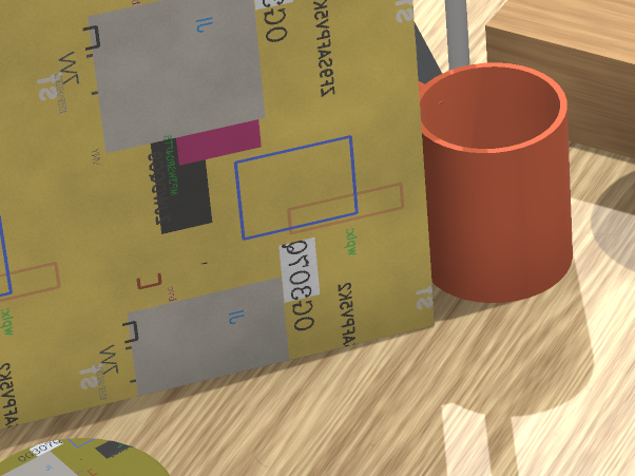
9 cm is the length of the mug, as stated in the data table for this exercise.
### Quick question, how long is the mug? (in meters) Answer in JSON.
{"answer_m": 0.09}

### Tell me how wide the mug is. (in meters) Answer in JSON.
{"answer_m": 0.05}

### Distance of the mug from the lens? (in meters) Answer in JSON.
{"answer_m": 1.42}

